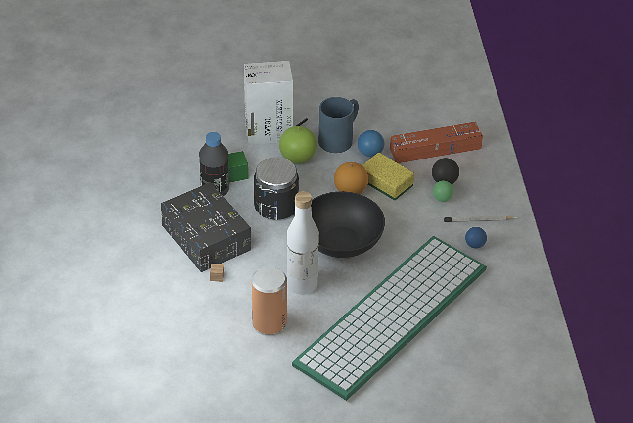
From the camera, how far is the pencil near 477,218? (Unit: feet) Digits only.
11
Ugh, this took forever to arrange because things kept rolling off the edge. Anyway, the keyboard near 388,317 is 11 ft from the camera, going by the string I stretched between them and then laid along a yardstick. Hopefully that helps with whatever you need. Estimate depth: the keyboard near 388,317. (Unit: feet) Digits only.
11
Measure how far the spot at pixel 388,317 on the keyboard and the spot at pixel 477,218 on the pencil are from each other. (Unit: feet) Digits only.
1
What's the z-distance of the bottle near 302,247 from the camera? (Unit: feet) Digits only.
11
